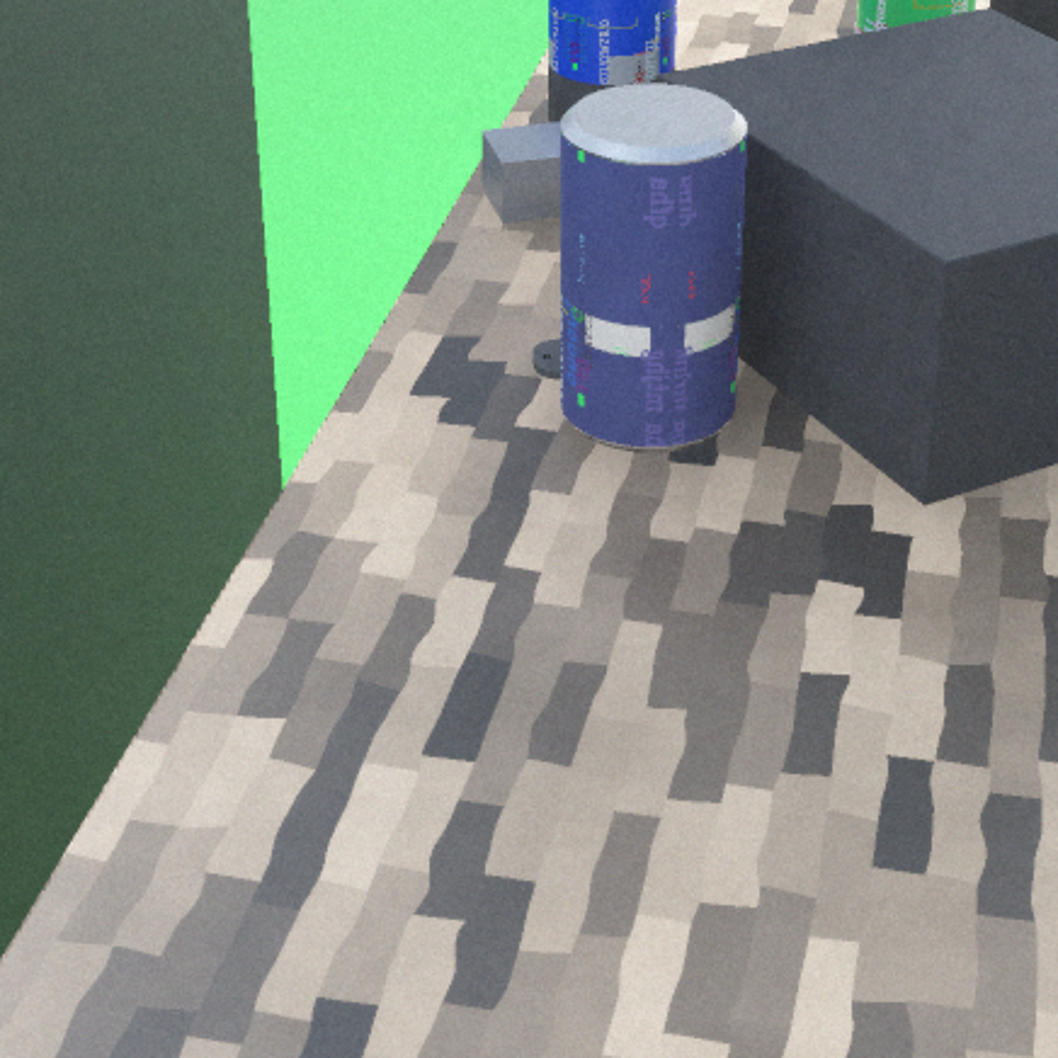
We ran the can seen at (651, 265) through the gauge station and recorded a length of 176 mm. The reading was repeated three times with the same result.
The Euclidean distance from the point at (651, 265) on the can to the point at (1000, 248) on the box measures 158 mm.
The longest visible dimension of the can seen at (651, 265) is 176 mm.
